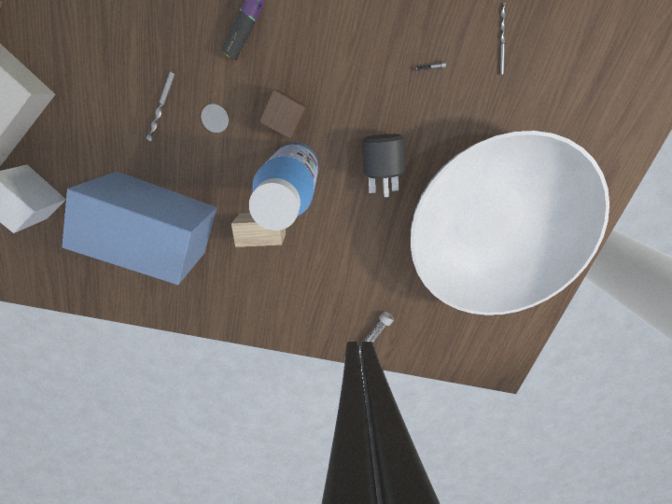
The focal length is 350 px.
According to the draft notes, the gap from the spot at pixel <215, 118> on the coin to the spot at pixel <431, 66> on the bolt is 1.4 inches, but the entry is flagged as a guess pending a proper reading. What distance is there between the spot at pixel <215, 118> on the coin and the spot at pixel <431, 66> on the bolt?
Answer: 7.7 inches
